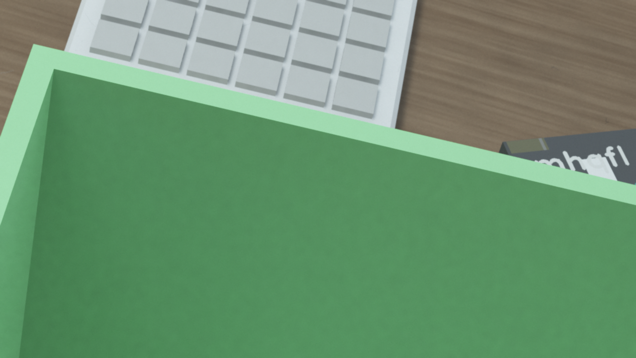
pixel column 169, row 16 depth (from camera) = 80 centimeters
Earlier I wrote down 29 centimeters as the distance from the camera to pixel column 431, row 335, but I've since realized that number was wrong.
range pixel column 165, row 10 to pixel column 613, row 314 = 33 centimeters
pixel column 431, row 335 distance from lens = 54 centimeters
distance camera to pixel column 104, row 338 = 56 centimeters
